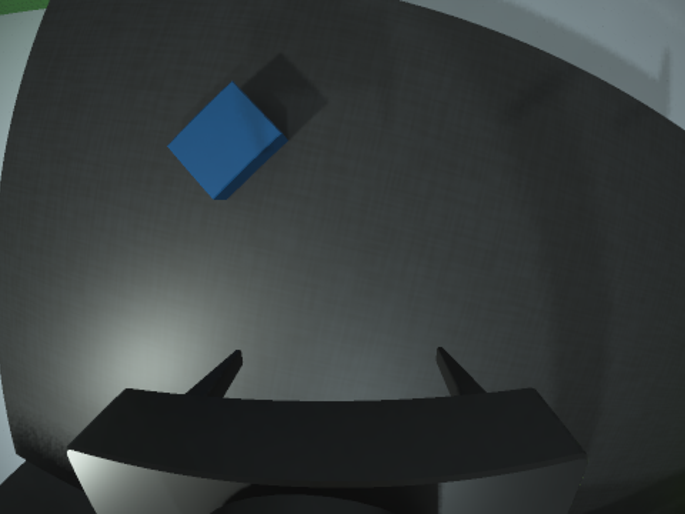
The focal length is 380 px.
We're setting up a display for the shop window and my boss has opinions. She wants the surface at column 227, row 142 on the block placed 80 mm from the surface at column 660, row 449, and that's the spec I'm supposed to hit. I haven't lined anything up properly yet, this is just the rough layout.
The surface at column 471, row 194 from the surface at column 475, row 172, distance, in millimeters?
21 mm

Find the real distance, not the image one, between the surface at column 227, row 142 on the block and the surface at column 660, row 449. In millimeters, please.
671 mm

